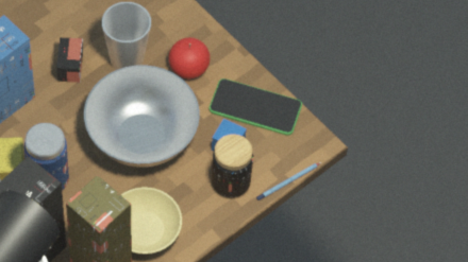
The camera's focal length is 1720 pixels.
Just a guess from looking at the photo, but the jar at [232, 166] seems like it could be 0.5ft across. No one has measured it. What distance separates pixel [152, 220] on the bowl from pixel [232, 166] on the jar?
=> 0.5ft
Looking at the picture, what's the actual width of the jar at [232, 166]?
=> 0.2ft
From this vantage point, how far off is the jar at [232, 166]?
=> 8.8ft
